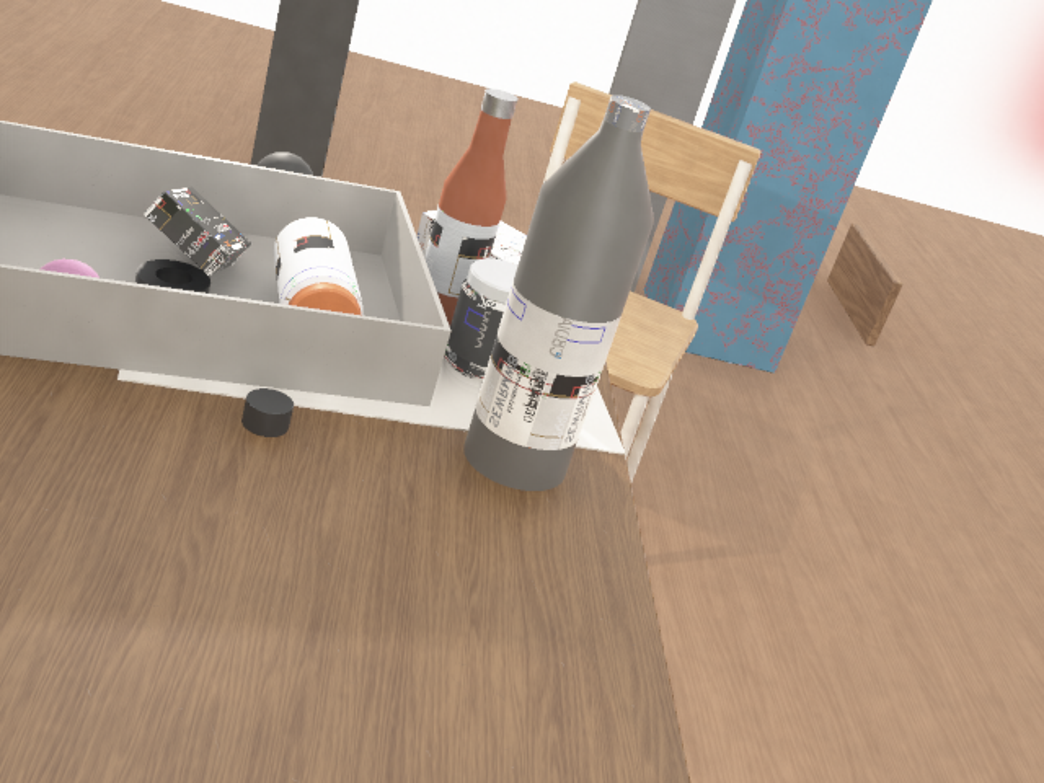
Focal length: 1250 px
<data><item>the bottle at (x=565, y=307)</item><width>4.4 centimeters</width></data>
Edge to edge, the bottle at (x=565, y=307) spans 4.4 centimeters.
